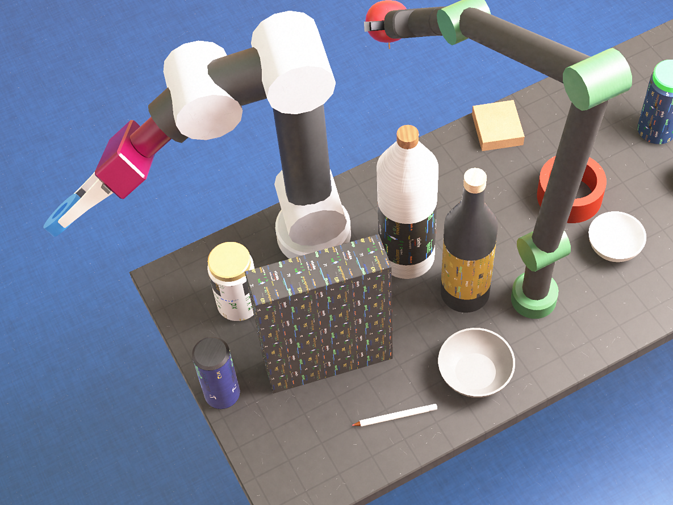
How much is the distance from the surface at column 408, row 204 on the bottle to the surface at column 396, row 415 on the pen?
roughly 0.31 m
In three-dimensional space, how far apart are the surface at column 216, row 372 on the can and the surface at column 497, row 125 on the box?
They're about 0.67 m apart.
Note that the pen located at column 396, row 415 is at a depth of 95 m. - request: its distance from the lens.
95 m can't be right. It looks like about 1.72 m.
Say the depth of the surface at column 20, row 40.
Roughly 3.29 m.
